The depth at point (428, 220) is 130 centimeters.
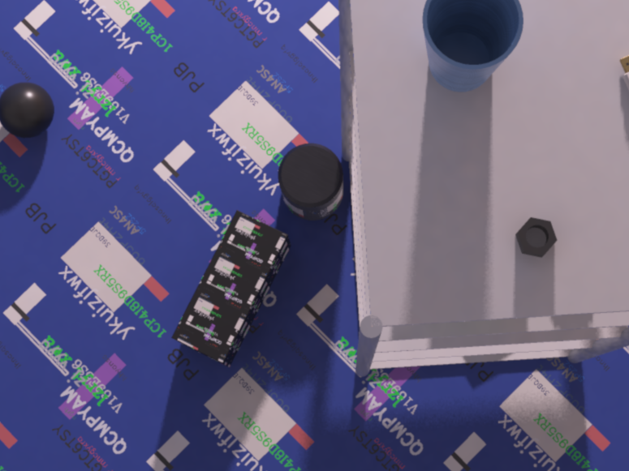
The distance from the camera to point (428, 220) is 130 centimeters.
